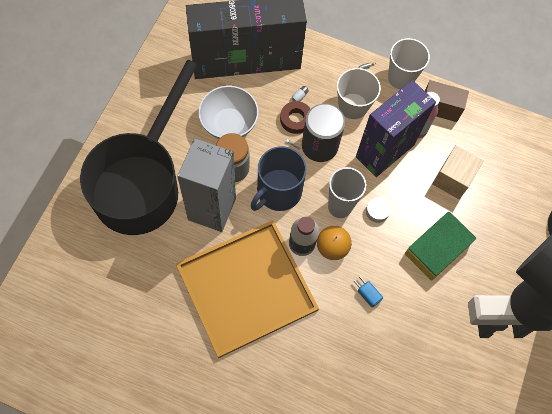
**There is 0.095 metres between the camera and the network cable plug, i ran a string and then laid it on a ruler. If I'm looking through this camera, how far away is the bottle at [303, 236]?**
about 1.213 metres

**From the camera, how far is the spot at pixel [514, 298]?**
about 0.882 metres

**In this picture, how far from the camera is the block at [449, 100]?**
about 1.361 metres

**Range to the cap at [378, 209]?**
about 1.311 metres

